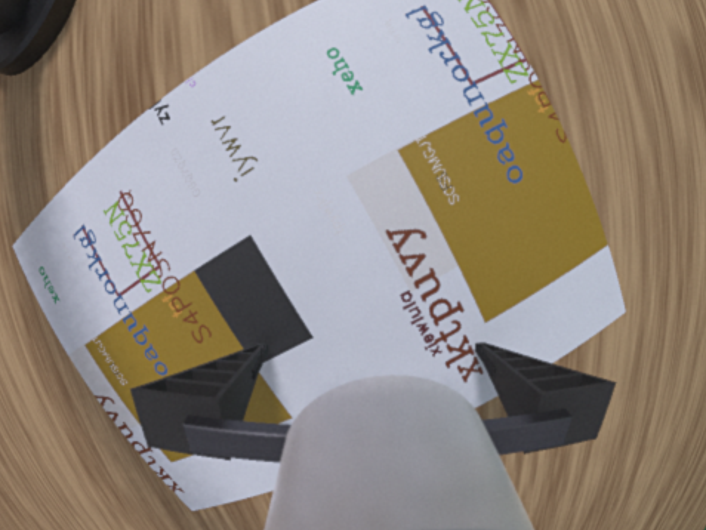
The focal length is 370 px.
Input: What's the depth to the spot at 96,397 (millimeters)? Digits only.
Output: 178
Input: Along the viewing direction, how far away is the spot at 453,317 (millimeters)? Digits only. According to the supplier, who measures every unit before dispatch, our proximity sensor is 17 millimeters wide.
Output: 164
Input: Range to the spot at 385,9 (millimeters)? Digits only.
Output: 136
